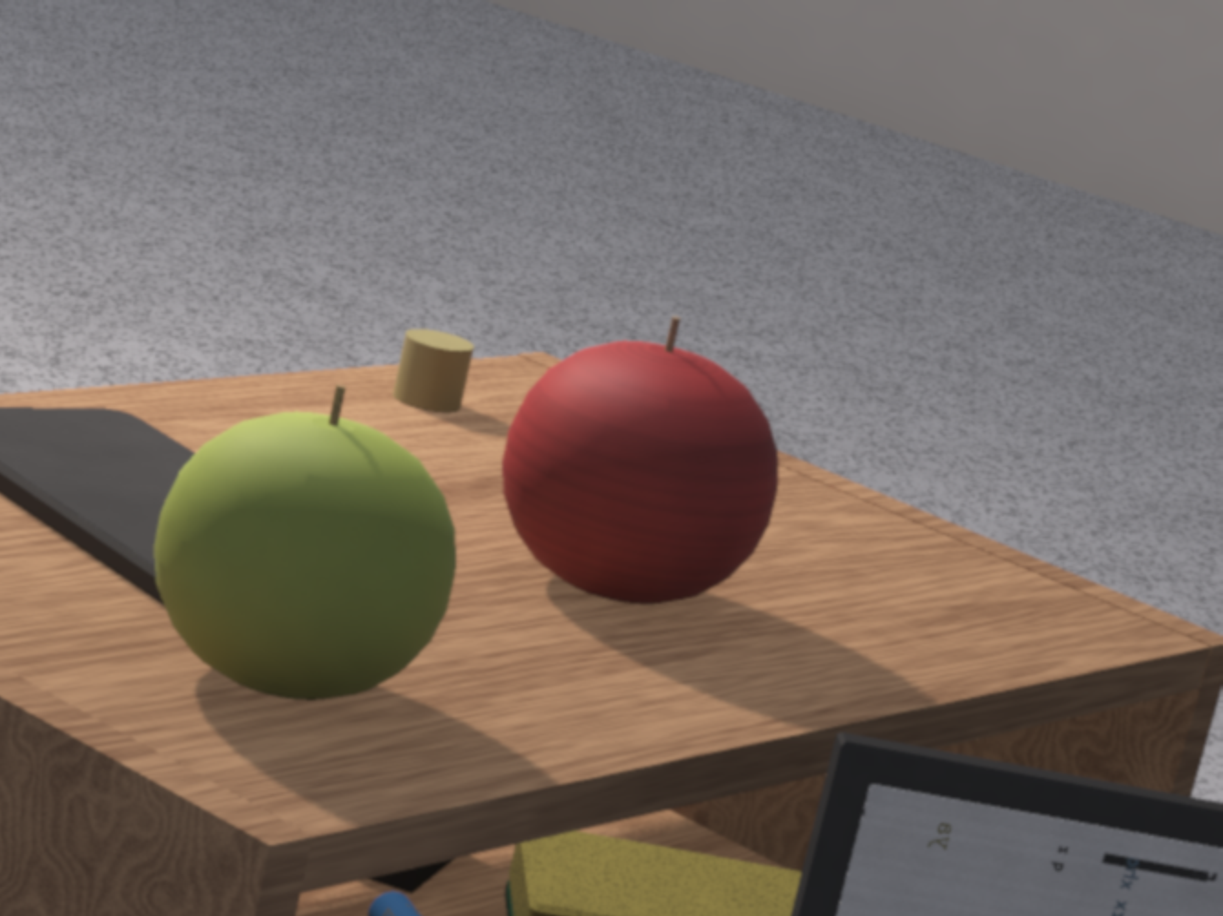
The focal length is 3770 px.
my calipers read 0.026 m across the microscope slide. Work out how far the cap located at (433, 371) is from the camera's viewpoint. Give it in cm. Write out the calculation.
Physical size ~ 2.2 cm
Edges: (400, 364), (466, 378)
Size in pixels = sqrt((466 - 400)**2 + (378 - 364)**2) = 67 px
Depth = focal length * physical size / size in pixels = 3770 * 2.2 / 67 = 123.8 cm
